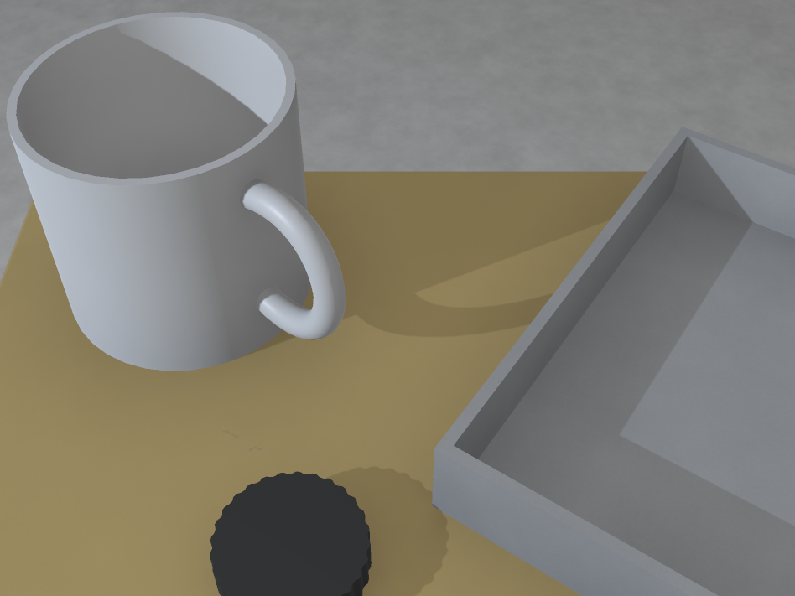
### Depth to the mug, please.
30.3 centimeters

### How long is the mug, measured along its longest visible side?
12.4 centimeters

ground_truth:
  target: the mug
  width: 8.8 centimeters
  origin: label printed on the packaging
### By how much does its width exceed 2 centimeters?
6.8 centimeters

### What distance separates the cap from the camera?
30 centimeters

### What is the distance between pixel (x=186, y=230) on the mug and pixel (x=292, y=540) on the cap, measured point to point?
9.9 centimeters

